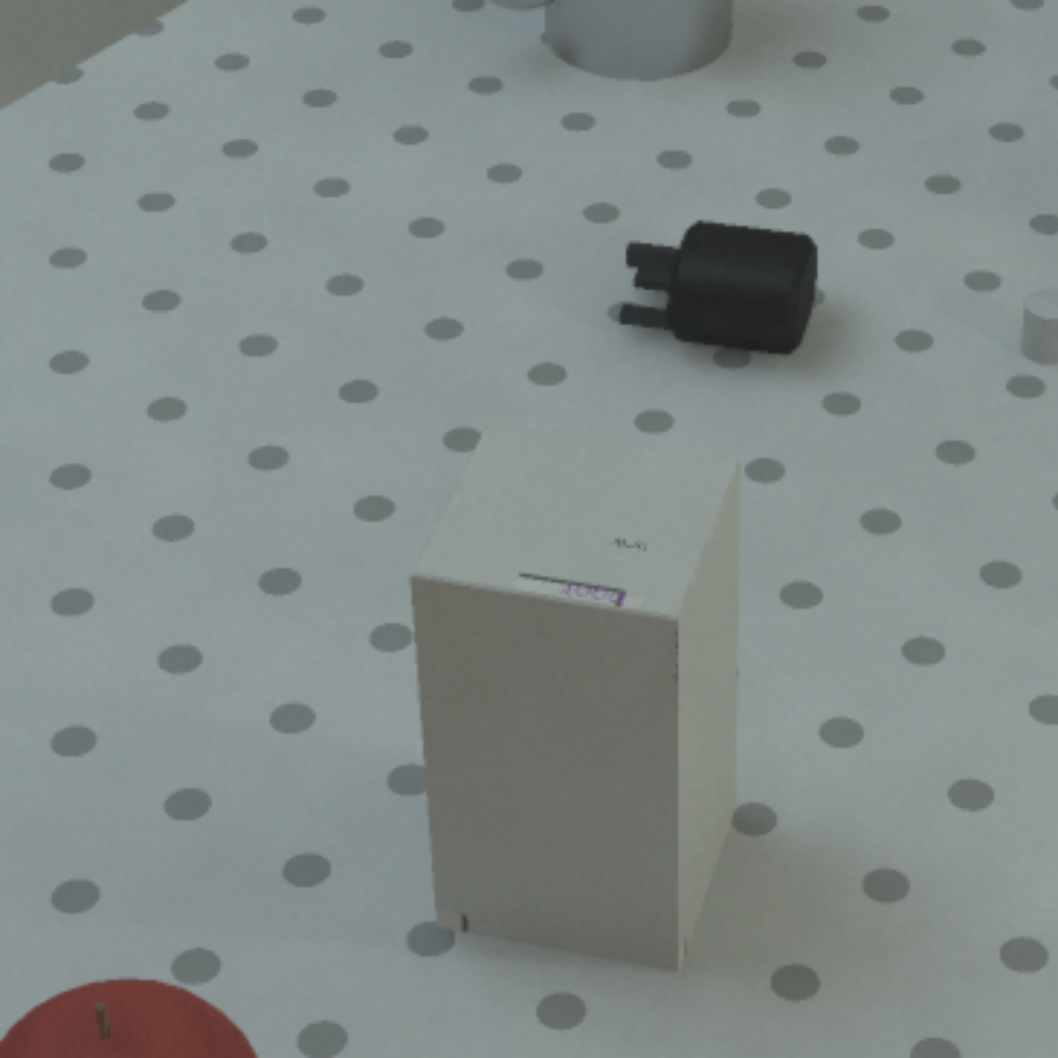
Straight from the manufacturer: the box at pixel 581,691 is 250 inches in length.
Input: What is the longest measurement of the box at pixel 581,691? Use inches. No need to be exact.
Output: About 5 inches, going by the photo. Is 250 inches a typo?
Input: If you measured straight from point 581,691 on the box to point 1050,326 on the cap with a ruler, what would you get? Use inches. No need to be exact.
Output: ~13 inches
